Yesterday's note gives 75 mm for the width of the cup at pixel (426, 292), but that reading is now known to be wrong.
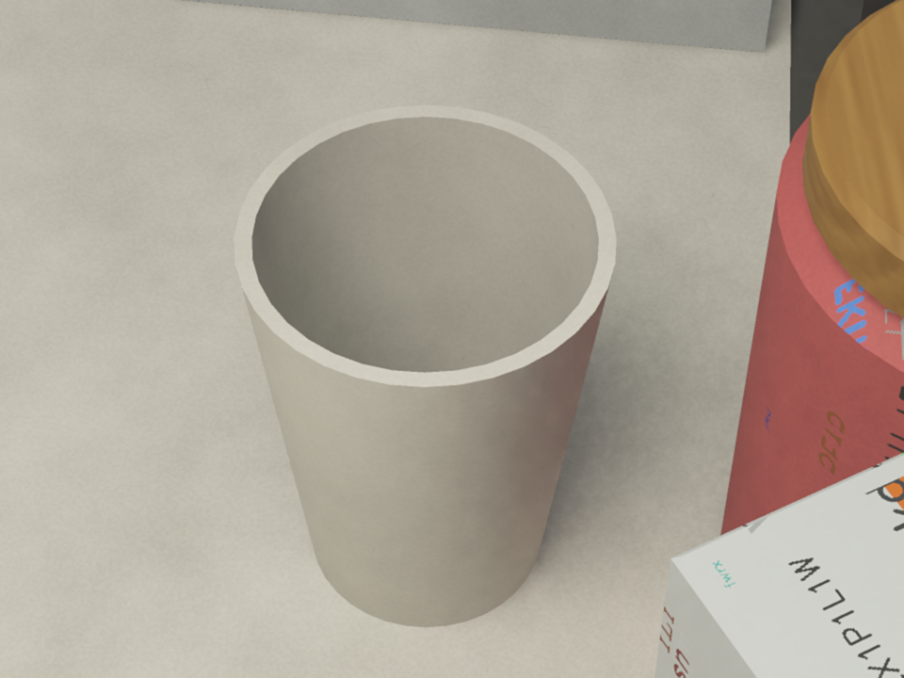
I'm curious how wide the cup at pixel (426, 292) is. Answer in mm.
61

